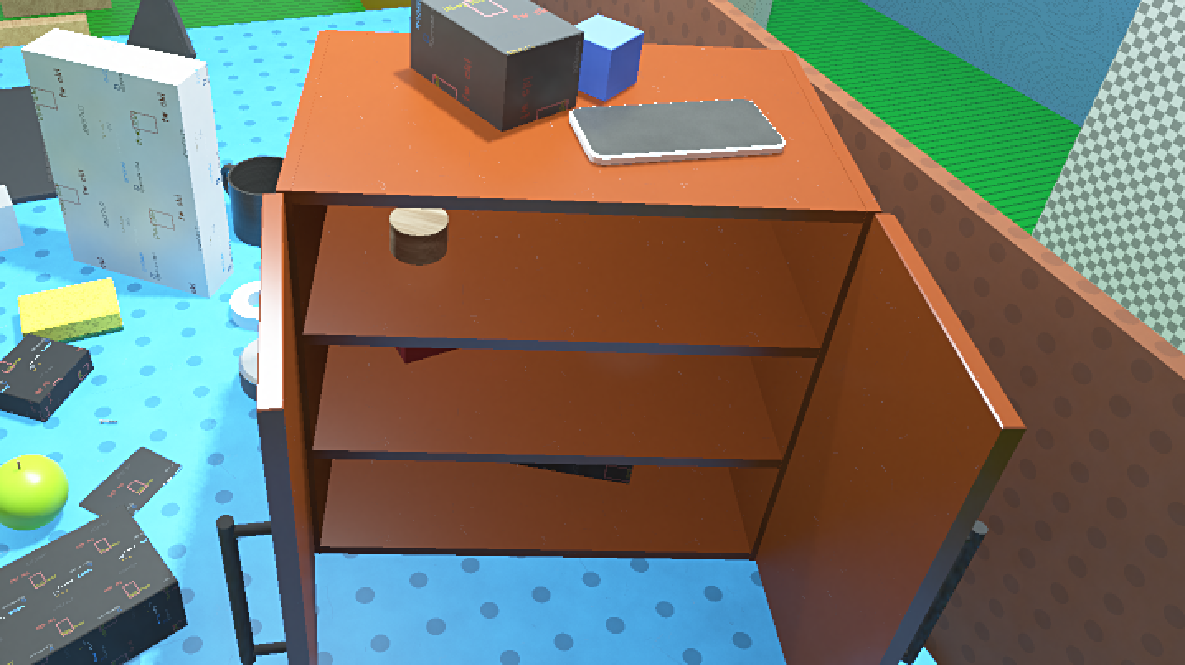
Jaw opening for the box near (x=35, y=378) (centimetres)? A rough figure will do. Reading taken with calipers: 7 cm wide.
7 cm
